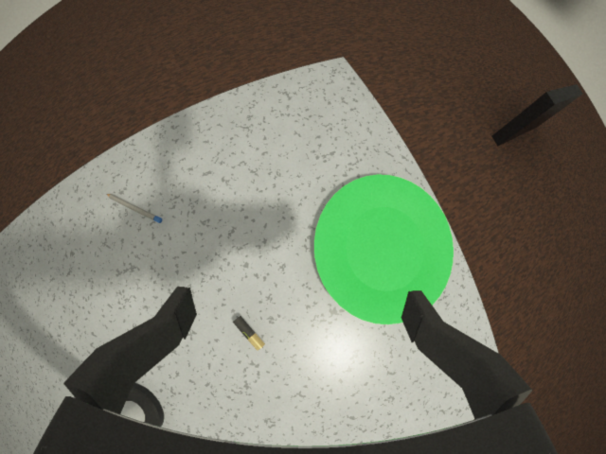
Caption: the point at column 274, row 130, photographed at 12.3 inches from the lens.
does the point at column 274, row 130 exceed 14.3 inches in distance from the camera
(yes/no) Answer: No
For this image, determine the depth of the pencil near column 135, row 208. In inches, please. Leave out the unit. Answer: 10.9
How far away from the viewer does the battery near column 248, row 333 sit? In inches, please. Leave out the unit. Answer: 10
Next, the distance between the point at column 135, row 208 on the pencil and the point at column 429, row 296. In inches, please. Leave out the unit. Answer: 13.9
